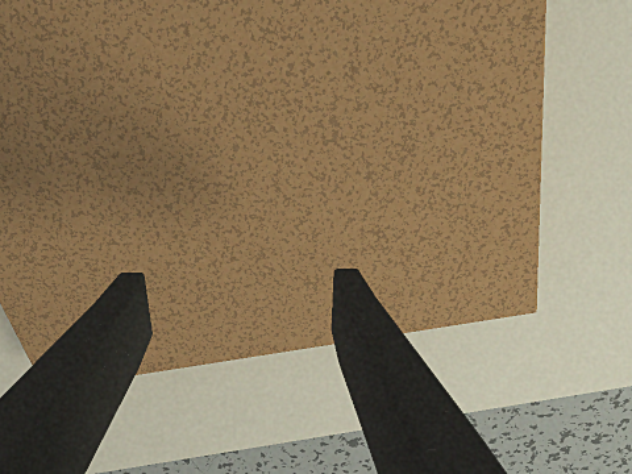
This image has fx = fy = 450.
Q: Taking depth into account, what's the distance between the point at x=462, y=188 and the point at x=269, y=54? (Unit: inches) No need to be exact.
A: 4 in
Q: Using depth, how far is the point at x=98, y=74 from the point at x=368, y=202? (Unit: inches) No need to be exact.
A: 5 in
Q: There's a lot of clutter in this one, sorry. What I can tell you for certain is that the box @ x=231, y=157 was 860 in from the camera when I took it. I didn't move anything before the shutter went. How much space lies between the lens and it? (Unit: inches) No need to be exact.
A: About 7 in, going by the photo. Is 860 in a typo?
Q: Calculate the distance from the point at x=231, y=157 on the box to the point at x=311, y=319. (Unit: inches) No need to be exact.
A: 3 in
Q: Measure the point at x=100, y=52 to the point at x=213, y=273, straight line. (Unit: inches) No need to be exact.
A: 4 in
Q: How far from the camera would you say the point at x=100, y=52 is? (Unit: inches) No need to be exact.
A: 7 in
